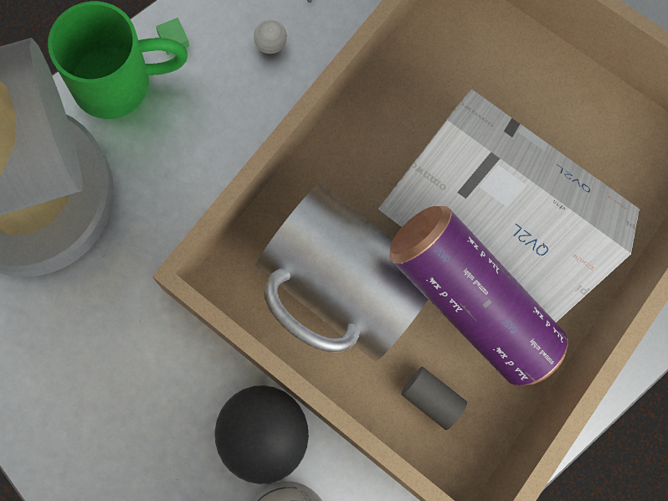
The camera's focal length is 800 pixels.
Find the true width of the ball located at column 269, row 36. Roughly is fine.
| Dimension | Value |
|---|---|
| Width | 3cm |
3cm
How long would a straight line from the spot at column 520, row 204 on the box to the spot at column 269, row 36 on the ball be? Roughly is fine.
approximately 27cm
